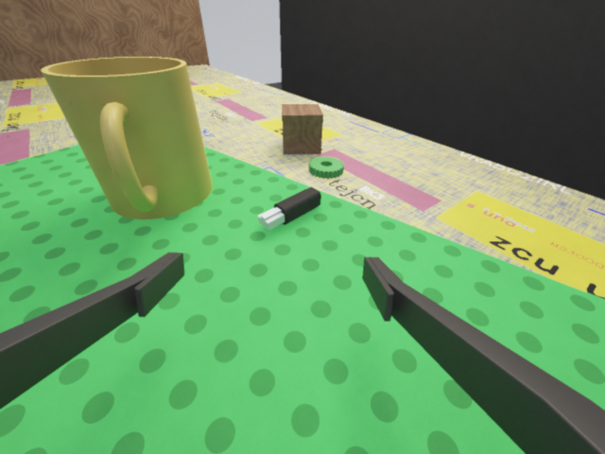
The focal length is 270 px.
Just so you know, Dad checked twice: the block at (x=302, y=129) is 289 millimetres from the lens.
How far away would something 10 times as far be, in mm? Going by the figure you gave, it's 2890 millimetres.
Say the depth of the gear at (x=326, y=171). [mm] It's 260 millimetres away.
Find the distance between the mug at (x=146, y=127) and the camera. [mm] The camera is 170 millimetres from the mug at (x=146, y=127).
